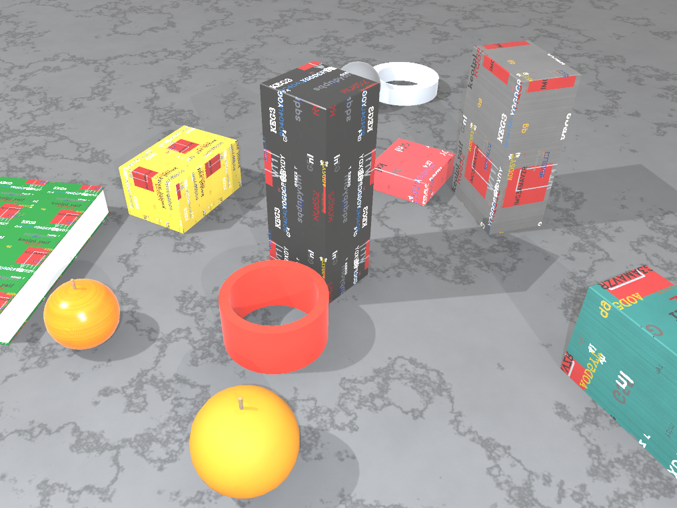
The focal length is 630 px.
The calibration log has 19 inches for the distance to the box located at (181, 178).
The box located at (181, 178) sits 19 inches from the camera.
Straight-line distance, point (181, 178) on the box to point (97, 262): 4 inches.
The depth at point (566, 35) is 34 inches.
